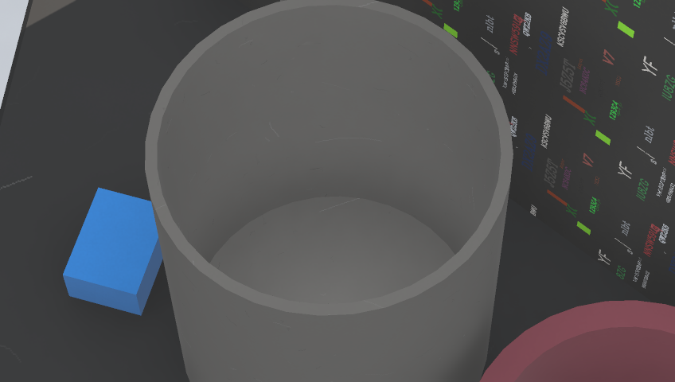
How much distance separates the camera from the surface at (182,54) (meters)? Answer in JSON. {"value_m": 0.623}
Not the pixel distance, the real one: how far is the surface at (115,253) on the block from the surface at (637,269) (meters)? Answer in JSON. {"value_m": 0.152}
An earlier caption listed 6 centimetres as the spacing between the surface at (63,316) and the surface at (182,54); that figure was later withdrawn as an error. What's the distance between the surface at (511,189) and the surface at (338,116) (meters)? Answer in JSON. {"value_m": 0.068}
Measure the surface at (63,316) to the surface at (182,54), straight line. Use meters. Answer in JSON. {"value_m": 0.097}
